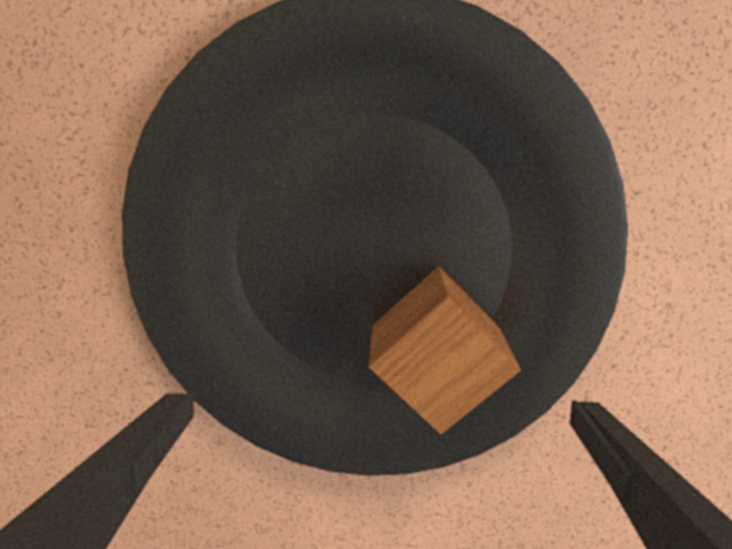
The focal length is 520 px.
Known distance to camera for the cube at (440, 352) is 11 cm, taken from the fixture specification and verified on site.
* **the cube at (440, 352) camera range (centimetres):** 11
